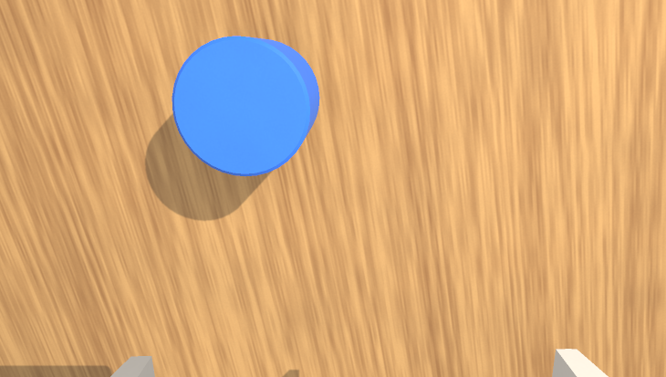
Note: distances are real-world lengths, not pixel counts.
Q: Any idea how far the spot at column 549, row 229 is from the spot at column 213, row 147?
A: Roughly 5.9 inches
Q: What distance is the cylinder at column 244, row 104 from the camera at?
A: Roughly 6.2 inches
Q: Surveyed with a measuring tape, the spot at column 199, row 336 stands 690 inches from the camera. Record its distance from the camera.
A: Roughly 9.2 inches. The 690 inches figure must have the wrong number or unit.
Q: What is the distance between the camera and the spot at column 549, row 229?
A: Roughly 8.2 inches
